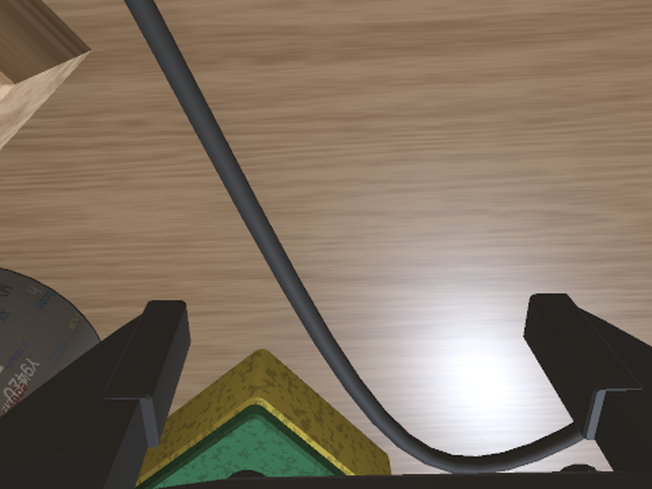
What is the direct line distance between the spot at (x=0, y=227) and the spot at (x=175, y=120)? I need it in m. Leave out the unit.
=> 0.065
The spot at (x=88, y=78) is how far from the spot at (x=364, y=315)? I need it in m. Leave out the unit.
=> 0.108
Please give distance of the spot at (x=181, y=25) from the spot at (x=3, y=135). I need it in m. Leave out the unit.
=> 0.053
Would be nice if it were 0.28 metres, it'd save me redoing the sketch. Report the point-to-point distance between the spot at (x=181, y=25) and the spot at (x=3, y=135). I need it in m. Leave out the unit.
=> 0.053
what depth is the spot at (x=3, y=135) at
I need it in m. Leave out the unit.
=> 0.144
